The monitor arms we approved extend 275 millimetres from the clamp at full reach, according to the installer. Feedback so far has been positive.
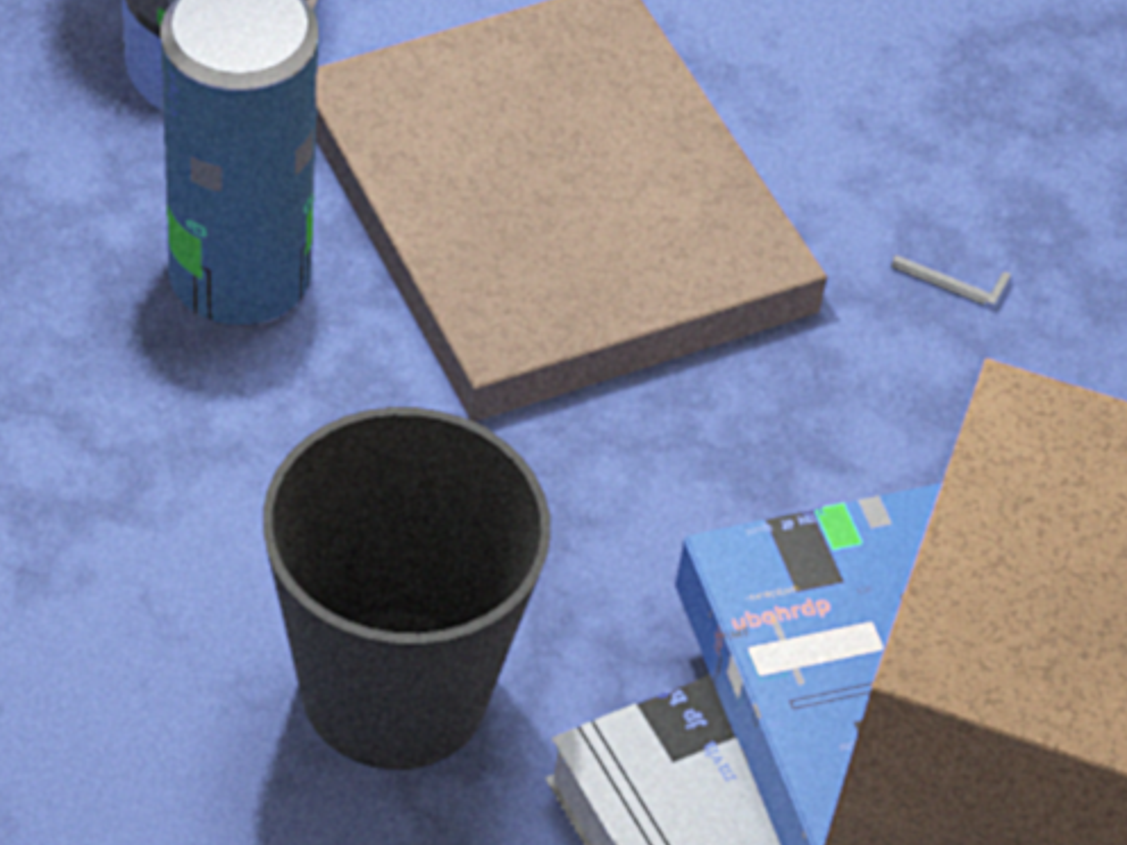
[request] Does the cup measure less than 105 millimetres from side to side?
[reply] Yes.
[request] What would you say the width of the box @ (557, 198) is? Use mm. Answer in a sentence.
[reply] I'd estimate 142 millimetres.
